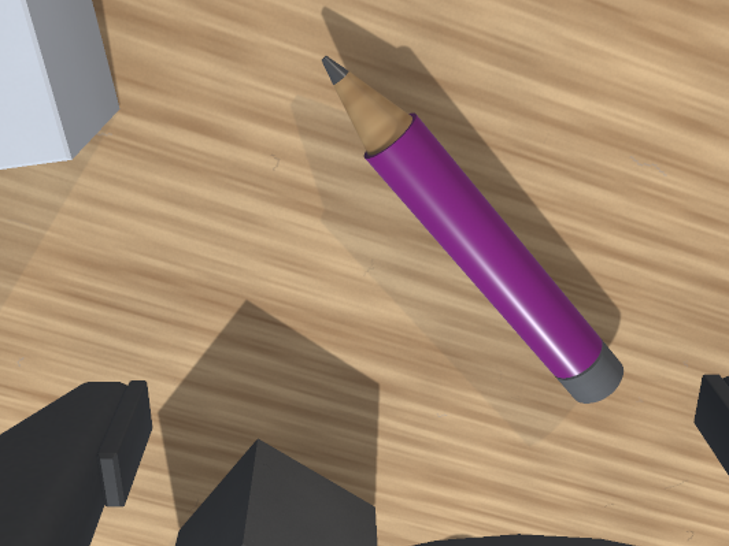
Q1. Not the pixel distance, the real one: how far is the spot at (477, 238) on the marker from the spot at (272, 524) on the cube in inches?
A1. Approx. 4 inches.

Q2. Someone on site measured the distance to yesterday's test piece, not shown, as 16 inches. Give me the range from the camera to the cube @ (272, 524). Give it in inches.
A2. Approx. 10 inches.

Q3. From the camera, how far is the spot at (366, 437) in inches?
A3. Approx. 11 inches.

